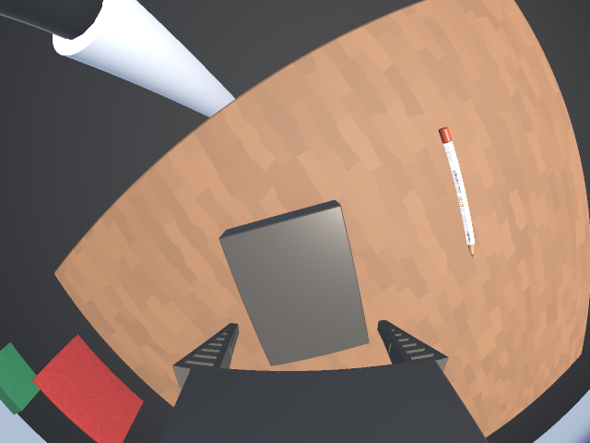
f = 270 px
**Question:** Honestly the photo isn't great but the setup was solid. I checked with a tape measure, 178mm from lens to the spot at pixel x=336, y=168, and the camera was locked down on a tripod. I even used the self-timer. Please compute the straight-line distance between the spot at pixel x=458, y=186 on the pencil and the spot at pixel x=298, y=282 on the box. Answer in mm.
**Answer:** ~137mm.

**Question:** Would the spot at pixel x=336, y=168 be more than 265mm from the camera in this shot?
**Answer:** Nope.

